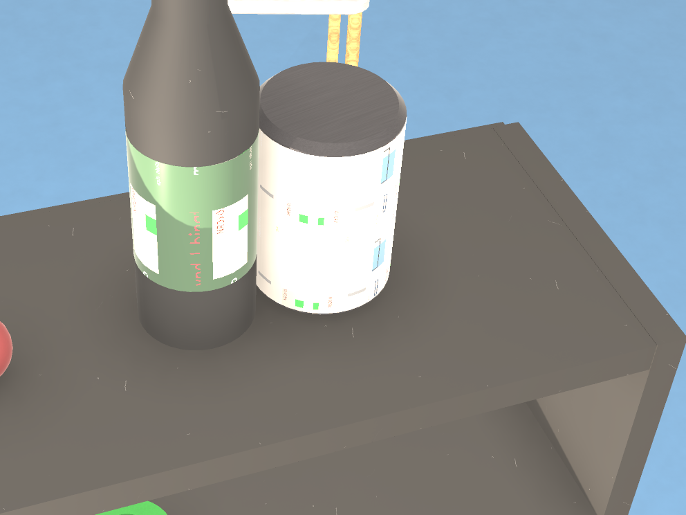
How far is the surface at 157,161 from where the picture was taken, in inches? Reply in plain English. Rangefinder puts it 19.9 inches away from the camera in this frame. The distance between the lens and the surface at 157,161 is 19.9 inches.
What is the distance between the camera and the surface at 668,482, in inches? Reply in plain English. Measured from the camera, the surface at 668,482 is 82 inches away.
